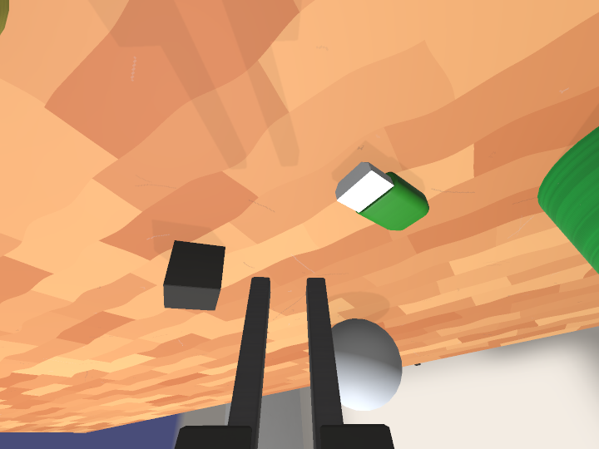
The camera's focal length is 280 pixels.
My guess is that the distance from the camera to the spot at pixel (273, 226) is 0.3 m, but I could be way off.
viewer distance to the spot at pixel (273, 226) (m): 0.15
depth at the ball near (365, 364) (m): 0.22
